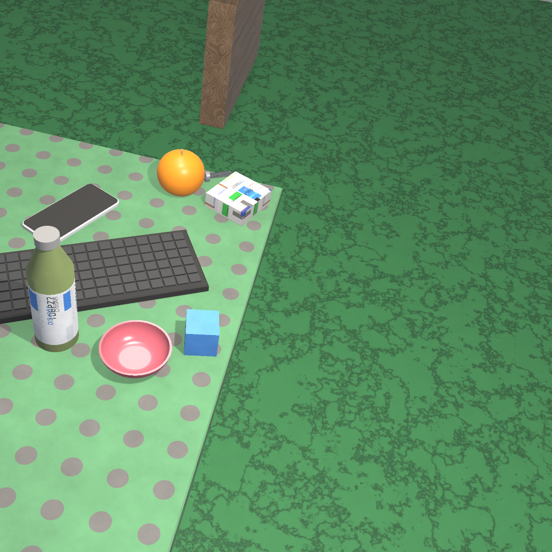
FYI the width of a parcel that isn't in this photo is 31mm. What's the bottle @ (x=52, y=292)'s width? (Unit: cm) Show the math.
Depth ≈ 89.4 cm
Opposite edges: (28, 290), (75, 287)
Apparent size = √((75 - 28)² + (290 - 287)²) = 47 px
Focal length ≈ 720 px
Real size = depth × apparent size / focal length = 89.4 × 47 / 720 = 5.8 cm
